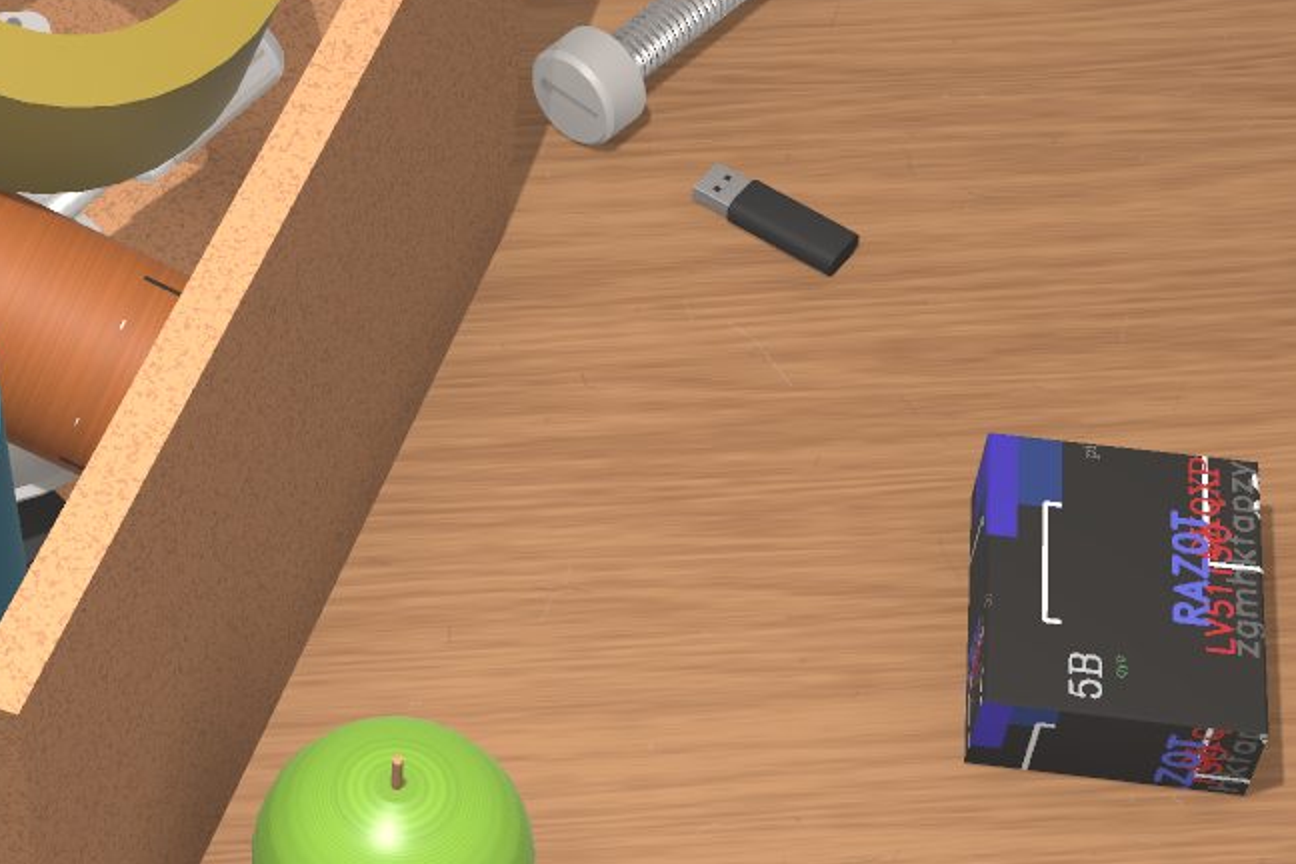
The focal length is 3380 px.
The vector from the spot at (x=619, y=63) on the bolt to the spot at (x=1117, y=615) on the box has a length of 216 millimetres.
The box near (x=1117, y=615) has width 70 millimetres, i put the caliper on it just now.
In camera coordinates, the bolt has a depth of 925 millimetres.
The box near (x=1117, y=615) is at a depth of 812 millimetres.
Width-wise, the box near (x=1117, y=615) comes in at 70 millimetres.
